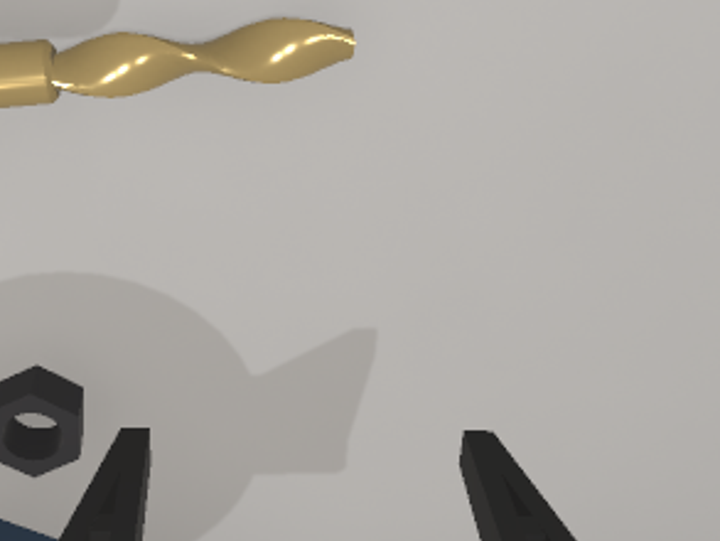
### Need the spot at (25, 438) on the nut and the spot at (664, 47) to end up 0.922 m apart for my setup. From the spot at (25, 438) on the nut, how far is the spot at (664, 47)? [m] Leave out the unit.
0.123

